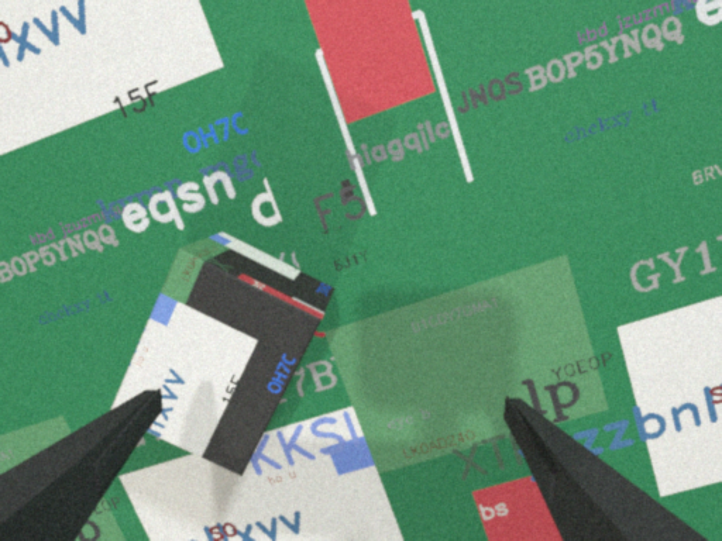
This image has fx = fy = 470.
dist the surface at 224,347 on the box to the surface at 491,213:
12.6 cm
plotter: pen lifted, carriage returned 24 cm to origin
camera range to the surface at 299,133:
20.8 cm
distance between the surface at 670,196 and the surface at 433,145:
10.5 cm
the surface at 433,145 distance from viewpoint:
20.6 cm
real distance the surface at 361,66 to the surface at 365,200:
5.6 cm
